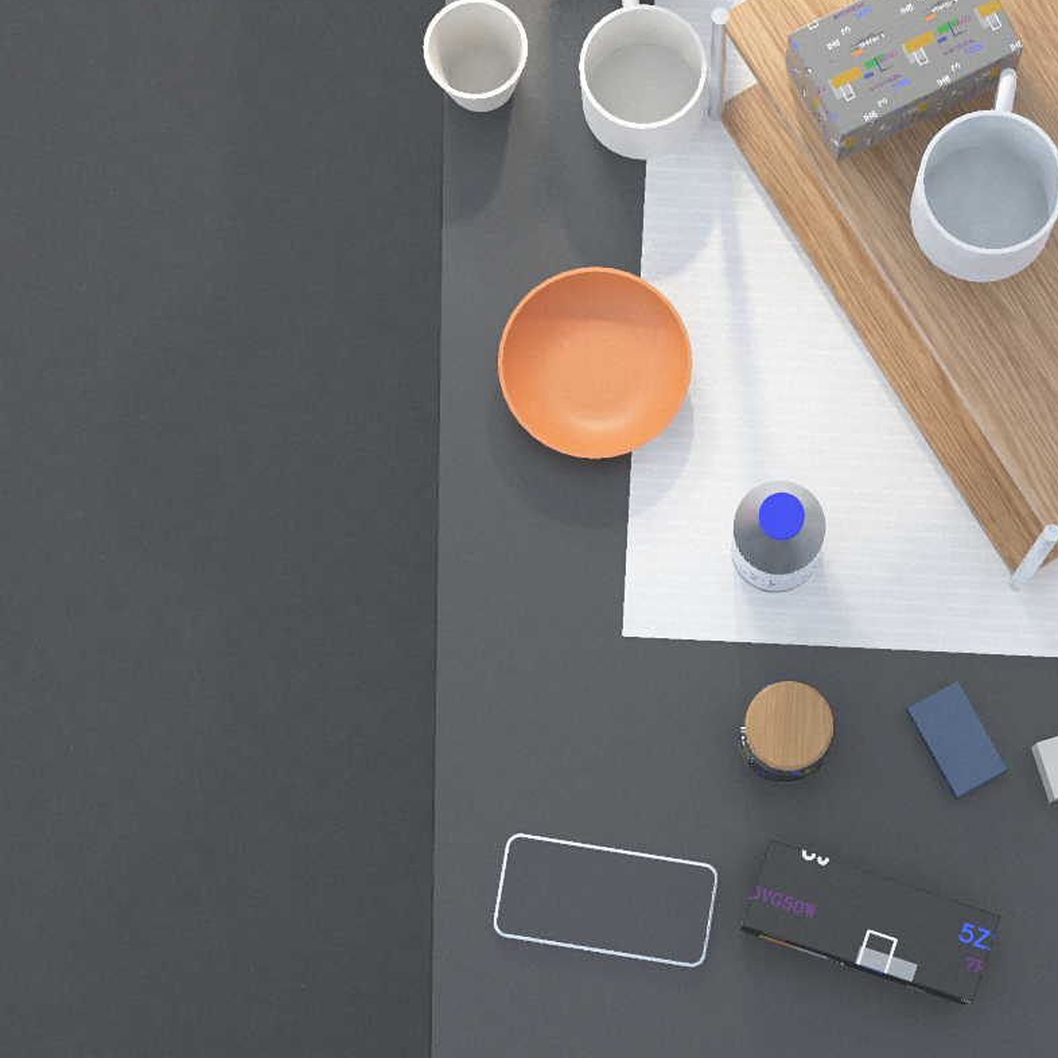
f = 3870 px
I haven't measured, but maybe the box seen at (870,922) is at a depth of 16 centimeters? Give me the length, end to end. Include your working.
Distance ≈ 255.9 cm
Endpoints: (756, 885), (986, 961)
Span in pixels = sqrt((986 - 756)^2 + (961 - 885)^2) = 242 px
Actual span = distance * span in pixels / focal length = 255.9 * 242 / 3870 = 16.0 cm
